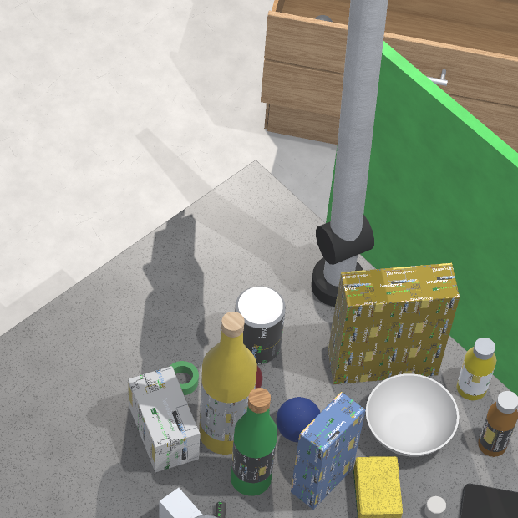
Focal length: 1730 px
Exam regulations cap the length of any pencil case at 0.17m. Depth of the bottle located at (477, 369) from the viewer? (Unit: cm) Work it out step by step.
True size ≈ 4.5 cm
Edges: (463, 364), (492, 373)
Apparent size = √((492 - 463)² + (373 - 364)²) = 30 px
Distance from the camera = focal length × true size / apparent size = 1730 × 4.5 / 30 = 259.5 cm
